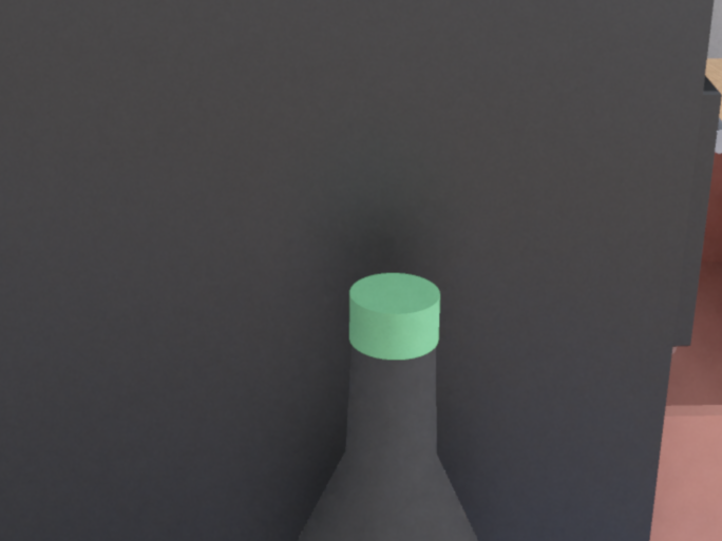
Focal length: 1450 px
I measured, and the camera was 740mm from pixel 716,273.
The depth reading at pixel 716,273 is 740mm.
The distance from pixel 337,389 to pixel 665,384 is 104mm.
